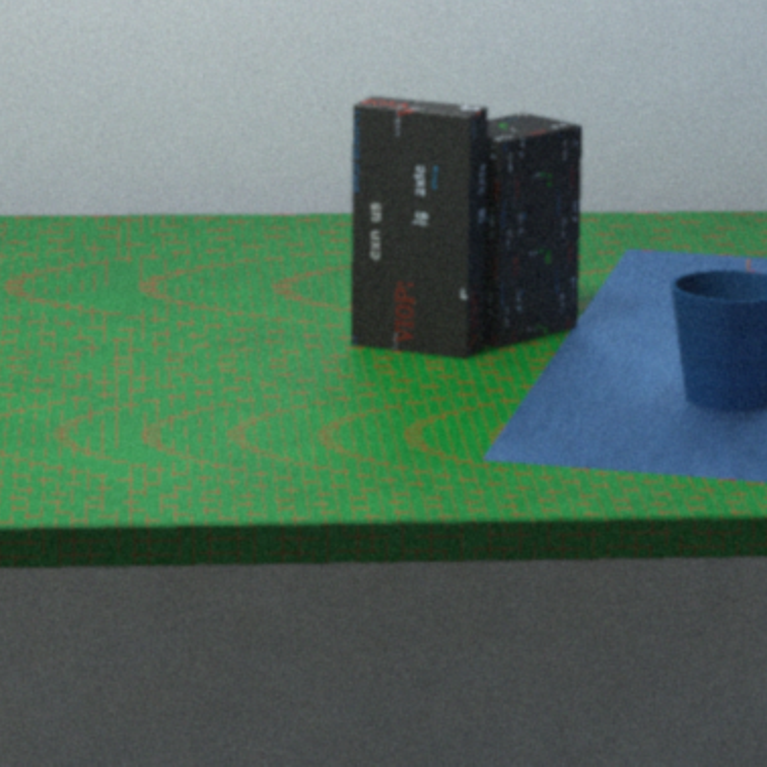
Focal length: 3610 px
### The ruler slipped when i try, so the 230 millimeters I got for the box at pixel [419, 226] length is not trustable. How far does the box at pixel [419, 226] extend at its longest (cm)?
~19 cm

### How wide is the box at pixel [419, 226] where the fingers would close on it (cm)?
~10 cm

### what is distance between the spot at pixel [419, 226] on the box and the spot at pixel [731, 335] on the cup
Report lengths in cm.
~27 cm

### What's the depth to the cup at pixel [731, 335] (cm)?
~257 cm

